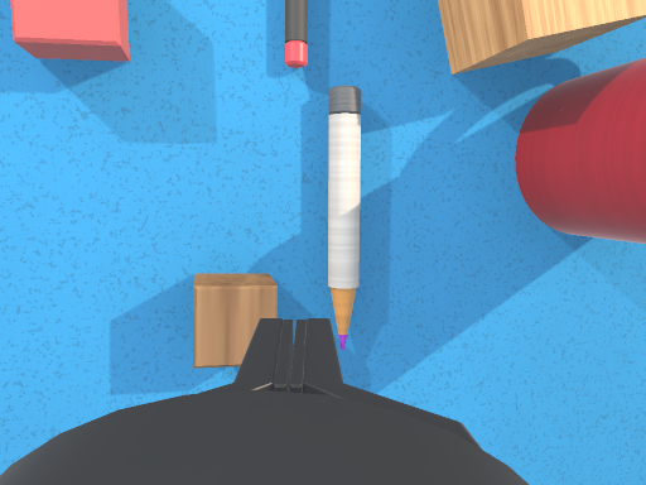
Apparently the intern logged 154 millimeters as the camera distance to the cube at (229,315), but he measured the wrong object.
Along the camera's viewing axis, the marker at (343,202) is 198 millimeters out.
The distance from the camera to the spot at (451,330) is 228 millimeters.
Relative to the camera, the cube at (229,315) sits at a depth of 176 millimeters.
